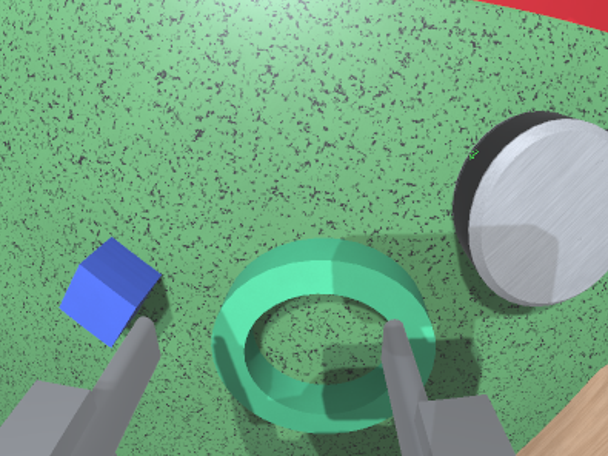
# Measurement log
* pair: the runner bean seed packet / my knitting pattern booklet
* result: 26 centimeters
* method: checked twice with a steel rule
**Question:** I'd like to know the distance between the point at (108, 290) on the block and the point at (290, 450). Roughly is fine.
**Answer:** I get 16 centimeters.

